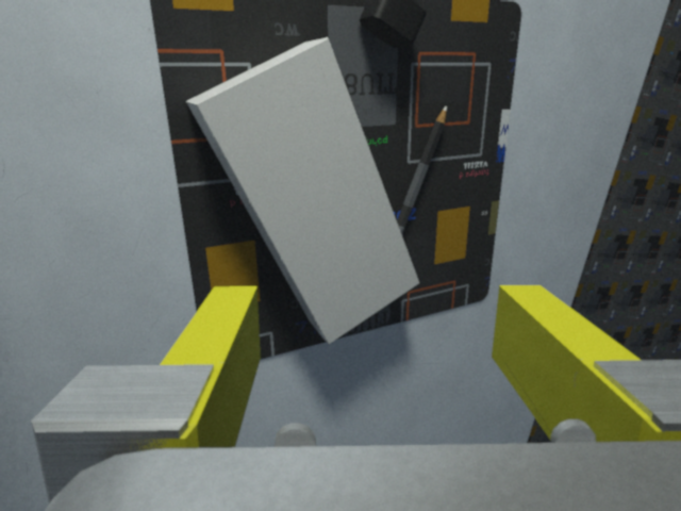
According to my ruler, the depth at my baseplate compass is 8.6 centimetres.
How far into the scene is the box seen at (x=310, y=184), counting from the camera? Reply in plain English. I'd estimate 35.6 centimetres.
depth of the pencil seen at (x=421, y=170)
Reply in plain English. 44.2 centimetres or so.
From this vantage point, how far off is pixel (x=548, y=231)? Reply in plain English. That's 56.9 centimetres.
